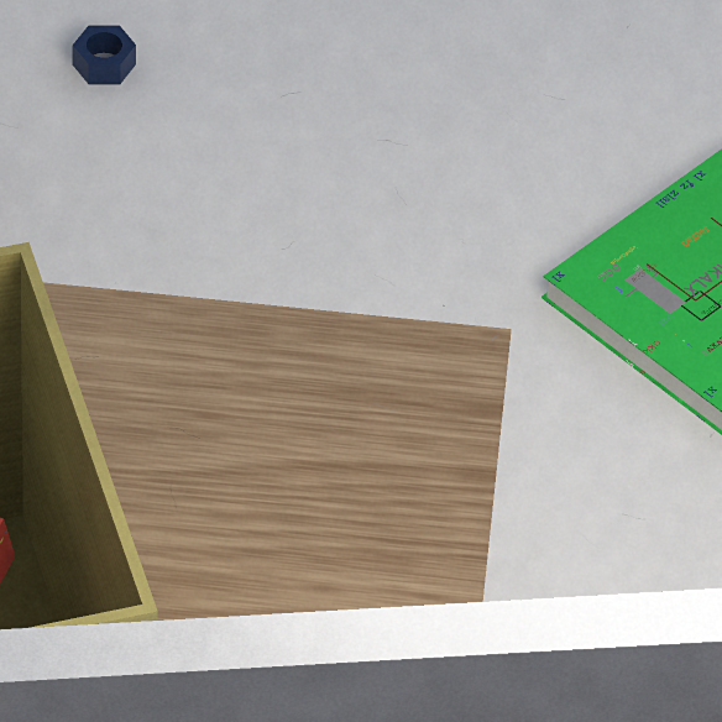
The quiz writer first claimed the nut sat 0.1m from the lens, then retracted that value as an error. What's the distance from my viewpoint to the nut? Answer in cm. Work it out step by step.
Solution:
Physical size ≈ 2.9 cm
Edge pixels: (73, 55), (135, 55)
Size in the image = 135 - 73 = 62 px
Focal length ≈ 5180 px
Depth = focal length × physical size / size in the image = 5180 × 2.9 / 62 = 242.3 cm
